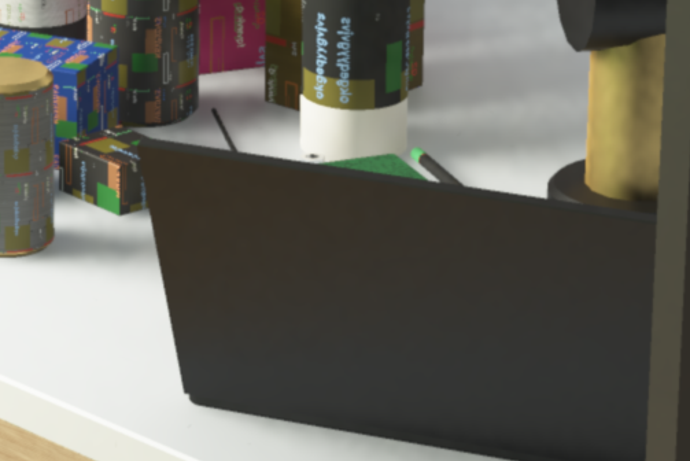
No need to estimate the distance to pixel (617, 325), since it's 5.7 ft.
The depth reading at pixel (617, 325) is 5.7 ft.
